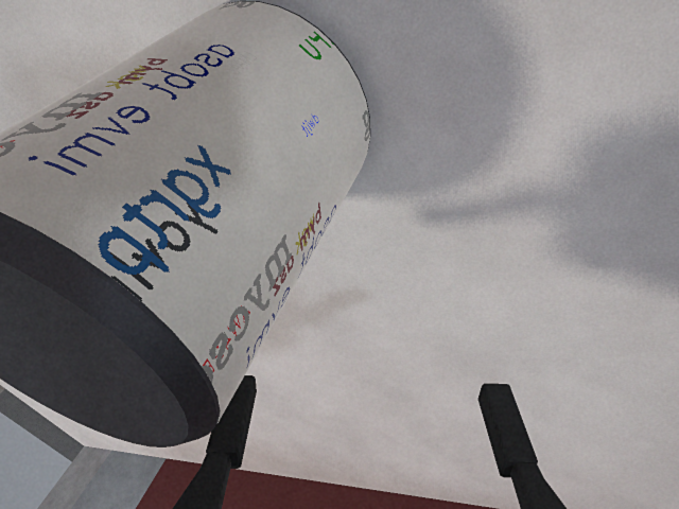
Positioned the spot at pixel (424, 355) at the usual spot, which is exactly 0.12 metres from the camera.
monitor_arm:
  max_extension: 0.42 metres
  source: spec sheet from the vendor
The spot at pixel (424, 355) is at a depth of 0.12 metres.
